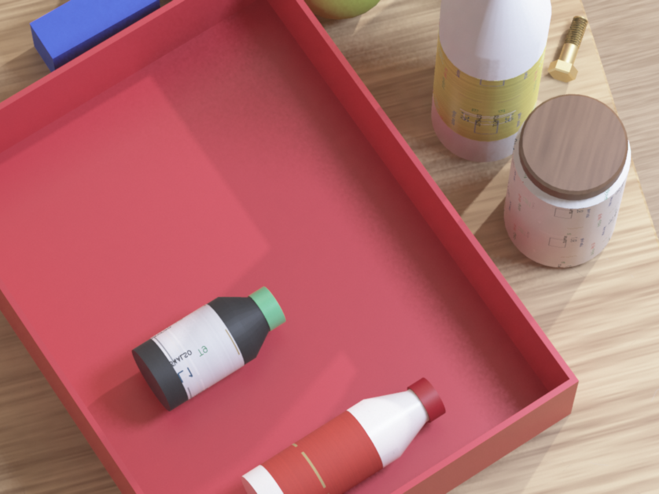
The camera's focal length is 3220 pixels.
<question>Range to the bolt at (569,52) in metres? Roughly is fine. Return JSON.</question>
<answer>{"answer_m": 2.4}</answer>
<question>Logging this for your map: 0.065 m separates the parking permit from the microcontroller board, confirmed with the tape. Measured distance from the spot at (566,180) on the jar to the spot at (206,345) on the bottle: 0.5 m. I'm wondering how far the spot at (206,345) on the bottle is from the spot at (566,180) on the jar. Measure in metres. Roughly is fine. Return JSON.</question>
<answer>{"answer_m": 0.5}</answer>
